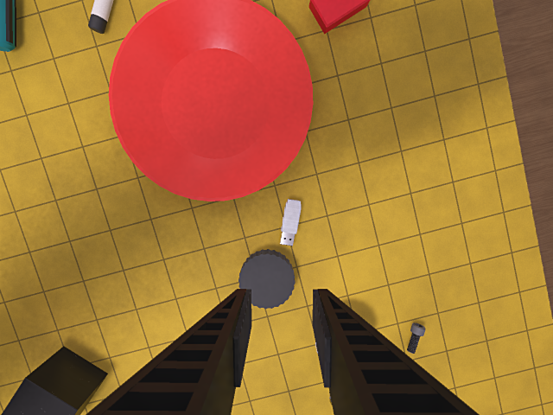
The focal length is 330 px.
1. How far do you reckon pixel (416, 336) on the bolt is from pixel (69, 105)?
0.39m
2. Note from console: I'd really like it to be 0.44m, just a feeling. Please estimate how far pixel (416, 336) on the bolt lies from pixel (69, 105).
0.39m
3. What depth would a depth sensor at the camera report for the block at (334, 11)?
0.28m
